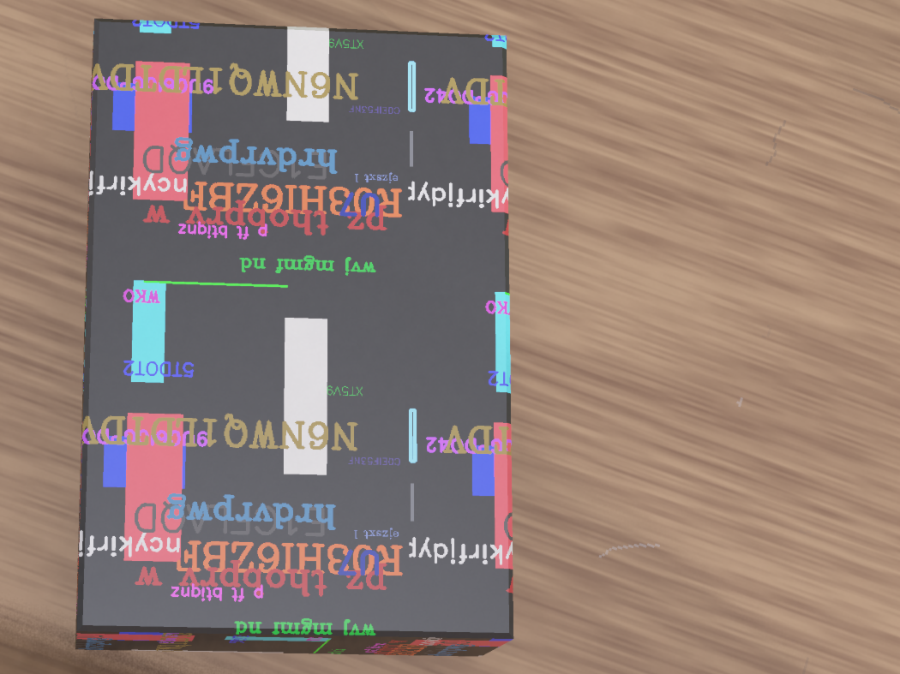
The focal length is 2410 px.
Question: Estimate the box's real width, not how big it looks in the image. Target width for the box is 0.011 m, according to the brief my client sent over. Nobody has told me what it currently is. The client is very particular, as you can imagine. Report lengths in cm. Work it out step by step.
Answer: Depth ≈ 36.1 cm
Endpoints: (84, 333), (509, 341)
Apparent size = √((509 - 84)² + (341 - 333)²) = 425 px
Physical size = depth × apparent size / focal length = 36.1 × 425 / 2410 = 6.4 cm
